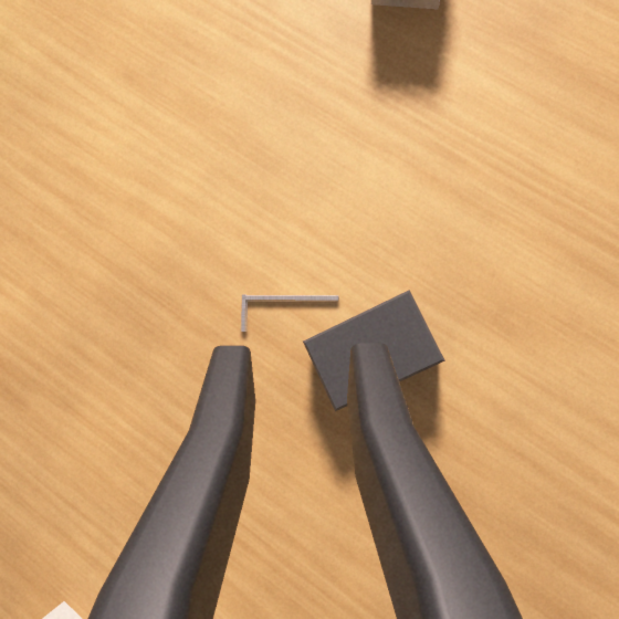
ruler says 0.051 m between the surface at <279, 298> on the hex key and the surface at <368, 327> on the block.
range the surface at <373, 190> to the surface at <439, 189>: 0.031 m
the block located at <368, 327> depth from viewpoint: 0.206 m
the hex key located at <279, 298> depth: 0.236 m
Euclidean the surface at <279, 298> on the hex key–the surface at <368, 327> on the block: 0.051 m
